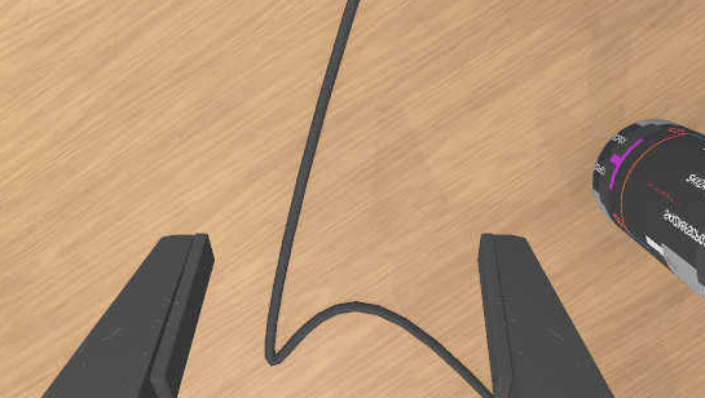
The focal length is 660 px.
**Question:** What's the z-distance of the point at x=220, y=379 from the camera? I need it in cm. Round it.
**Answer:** The camera is 32 cm from the point at x=220, y=379.

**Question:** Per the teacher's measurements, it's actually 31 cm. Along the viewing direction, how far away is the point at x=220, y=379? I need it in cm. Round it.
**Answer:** That's given as 31 cm.

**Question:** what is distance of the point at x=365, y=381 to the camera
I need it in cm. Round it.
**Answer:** That's 31 cm.

